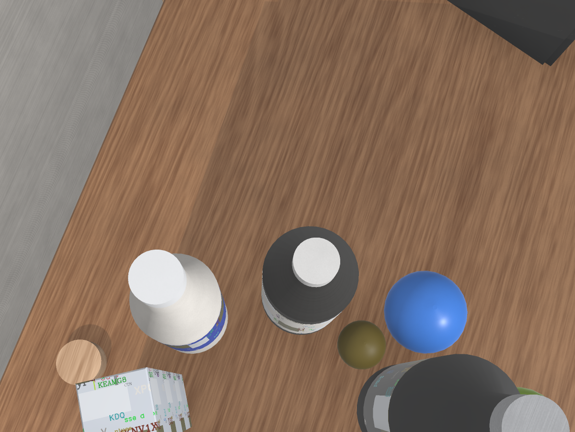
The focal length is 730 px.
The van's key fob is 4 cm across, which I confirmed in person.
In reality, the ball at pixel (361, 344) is 4 cm wide.
